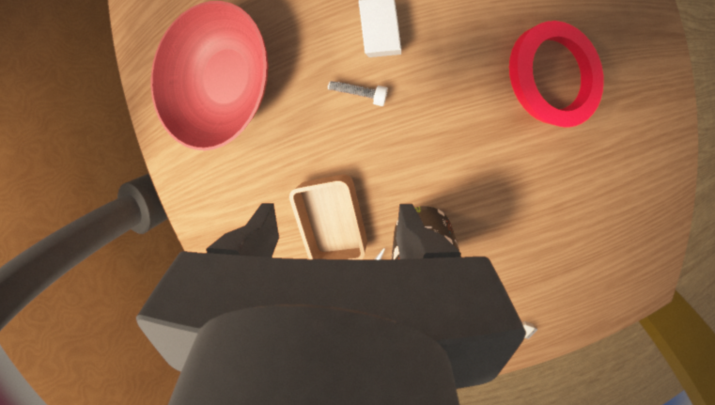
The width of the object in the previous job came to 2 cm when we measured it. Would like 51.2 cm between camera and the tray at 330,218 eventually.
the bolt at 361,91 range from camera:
26.1 cm
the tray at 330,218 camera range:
32.5 cm
